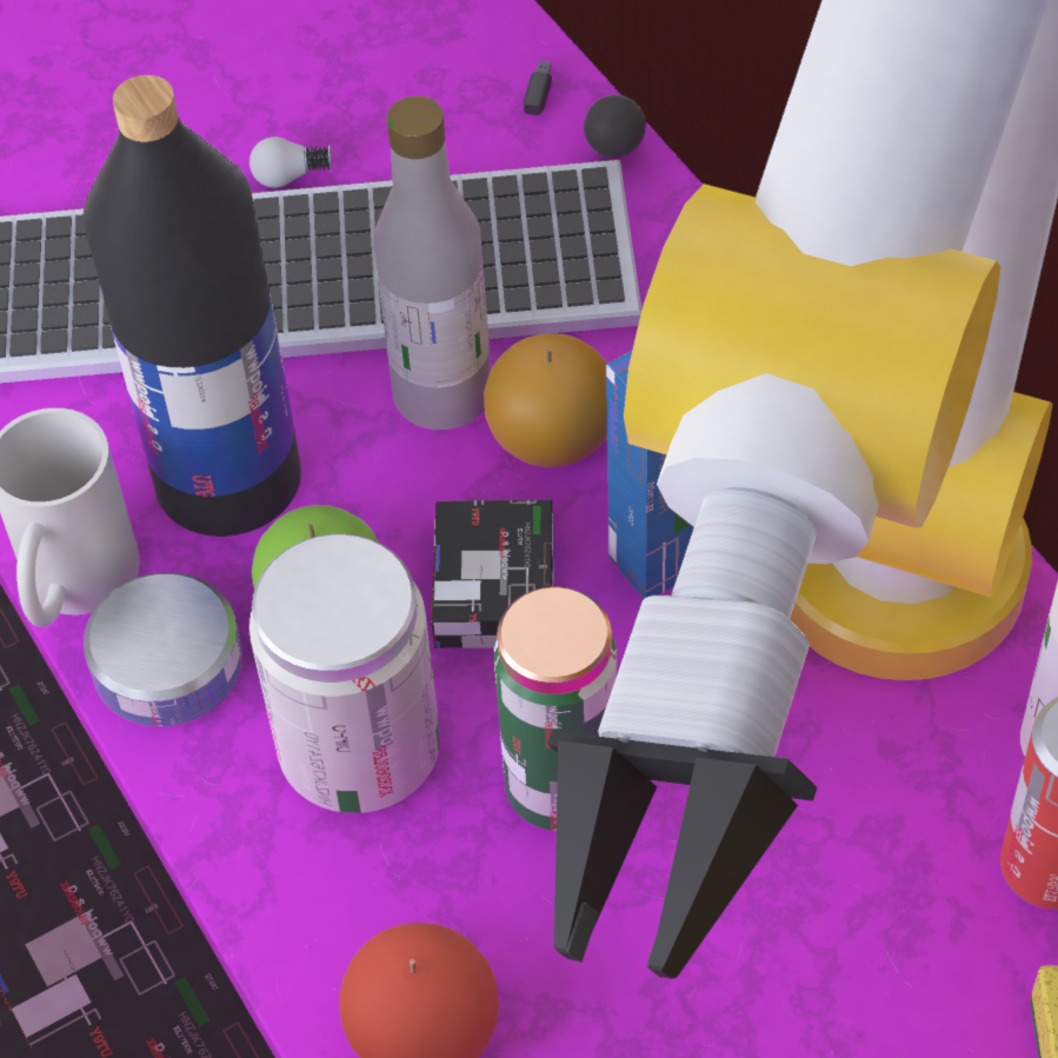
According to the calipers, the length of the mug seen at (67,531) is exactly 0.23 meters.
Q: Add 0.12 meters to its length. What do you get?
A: 0.35 meters
